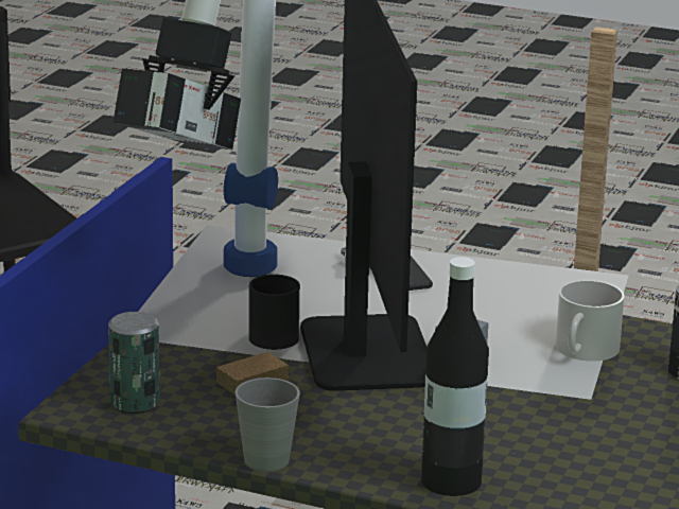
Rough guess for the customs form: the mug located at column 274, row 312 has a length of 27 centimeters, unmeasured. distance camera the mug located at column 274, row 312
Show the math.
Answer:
Physical size ≈ 11.0 cm
Endpoints: (273, 349), (275, 275)
Apparent size = √((275 − 273)² + (349 − 275)²) = 74 px
Focal length ≈ 2140 px
Depth = focal length × physical size / apparent size = 2140 × 11.0 / 74 = 318.1 cm
